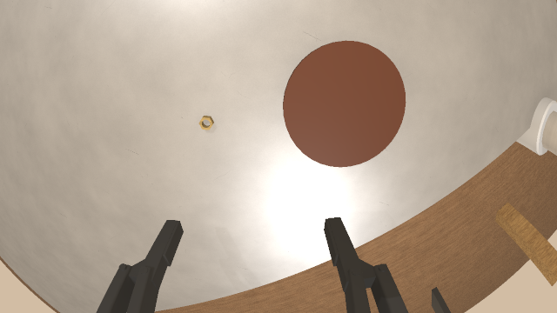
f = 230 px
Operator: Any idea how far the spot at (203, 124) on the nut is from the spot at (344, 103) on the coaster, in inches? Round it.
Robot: 4 inches.
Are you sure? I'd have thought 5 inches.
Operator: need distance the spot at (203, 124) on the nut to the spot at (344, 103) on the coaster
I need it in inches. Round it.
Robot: 4 inches.
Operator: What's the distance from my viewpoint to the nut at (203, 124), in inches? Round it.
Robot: 7 inches.
